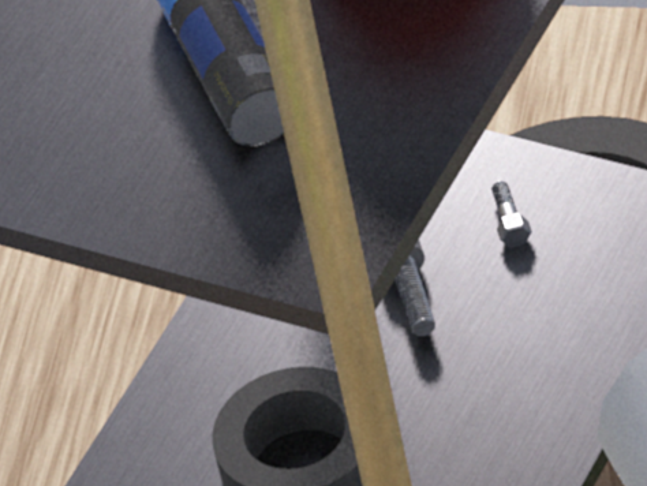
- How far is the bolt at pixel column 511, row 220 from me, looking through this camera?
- Around 1.6 m.
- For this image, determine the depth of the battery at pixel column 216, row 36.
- That's 1.4 m.
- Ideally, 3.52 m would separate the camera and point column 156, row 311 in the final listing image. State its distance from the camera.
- The depth is 1.88 m.
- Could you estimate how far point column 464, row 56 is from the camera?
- Somewhere near 1.41 m.
